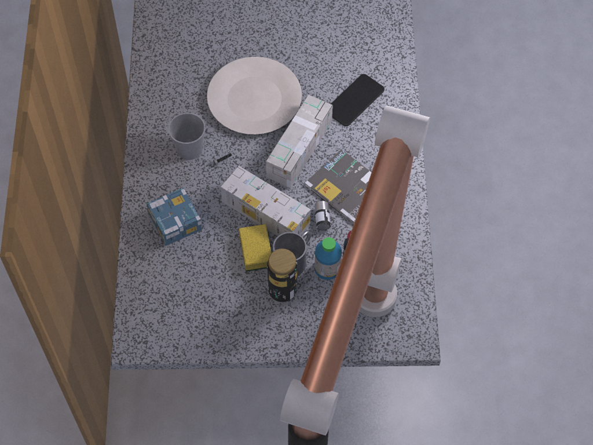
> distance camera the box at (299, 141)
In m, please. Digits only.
2.8
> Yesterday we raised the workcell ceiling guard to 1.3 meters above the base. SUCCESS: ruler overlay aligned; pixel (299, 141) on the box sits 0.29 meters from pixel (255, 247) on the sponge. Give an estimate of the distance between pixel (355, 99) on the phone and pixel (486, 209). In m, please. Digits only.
0.83
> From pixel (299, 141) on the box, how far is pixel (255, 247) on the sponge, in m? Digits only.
0.29
